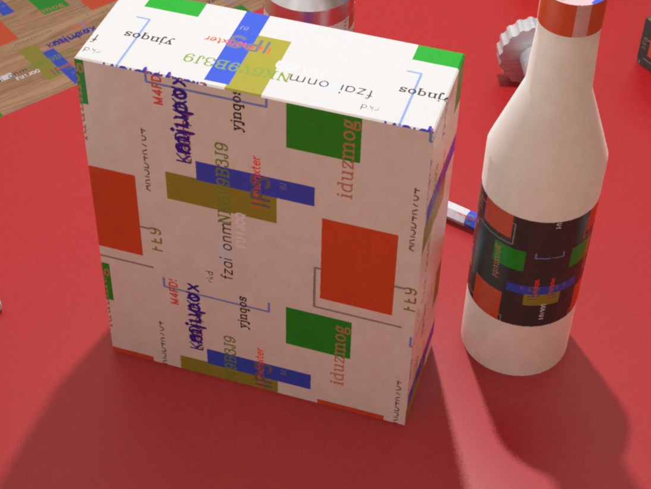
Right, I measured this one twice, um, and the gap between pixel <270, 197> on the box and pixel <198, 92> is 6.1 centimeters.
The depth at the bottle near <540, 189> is 61.8 centimeters.
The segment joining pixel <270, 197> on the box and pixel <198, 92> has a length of 6.1 centimeters.
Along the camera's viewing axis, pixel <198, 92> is 57.2 centimeters out.
